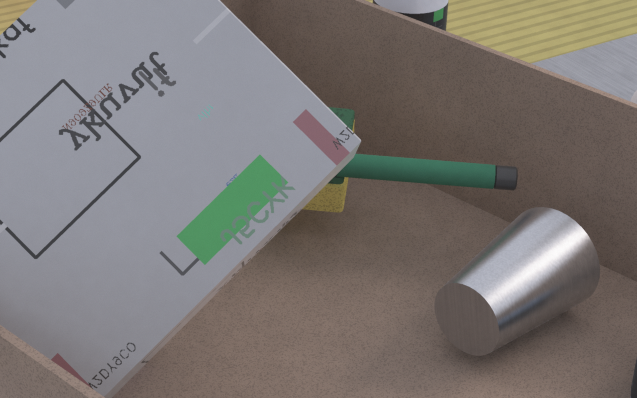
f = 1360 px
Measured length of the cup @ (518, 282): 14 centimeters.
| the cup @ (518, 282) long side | 14 centimeters |
